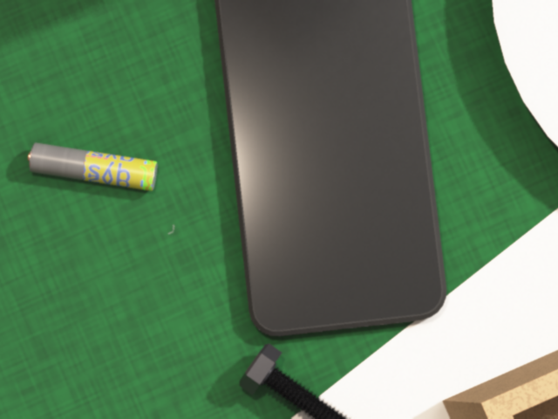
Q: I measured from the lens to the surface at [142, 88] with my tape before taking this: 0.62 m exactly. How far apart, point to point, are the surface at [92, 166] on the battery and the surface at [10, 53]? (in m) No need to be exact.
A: 0.05
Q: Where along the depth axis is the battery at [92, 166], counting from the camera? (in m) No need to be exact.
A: 0.61
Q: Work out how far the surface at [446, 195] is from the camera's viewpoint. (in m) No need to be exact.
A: 0.62
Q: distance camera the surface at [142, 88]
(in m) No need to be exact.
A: 0.62
